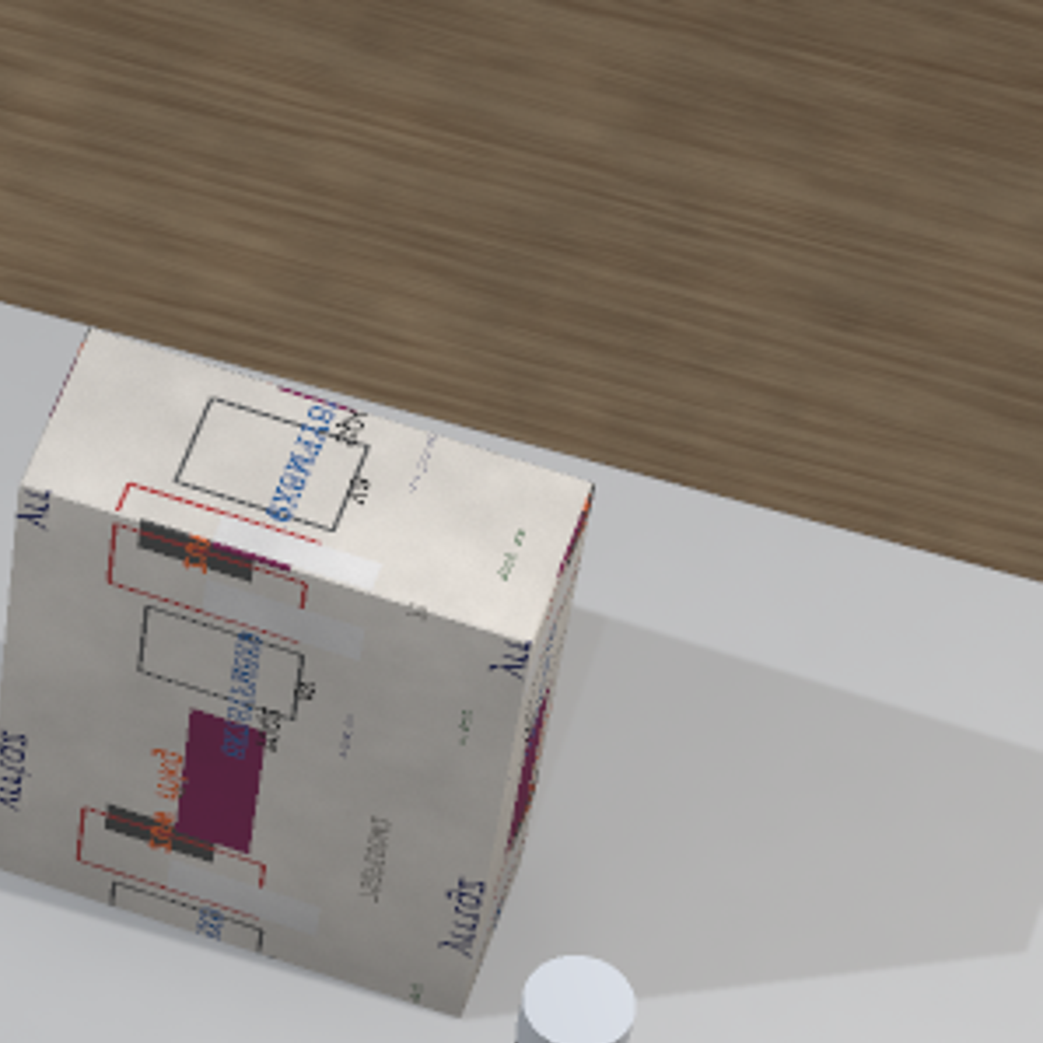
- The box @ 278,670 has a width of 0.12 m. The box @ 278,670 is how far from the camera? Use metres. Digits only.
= 1.62
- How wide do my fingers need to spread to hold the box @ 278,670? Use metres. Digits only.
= 0.12
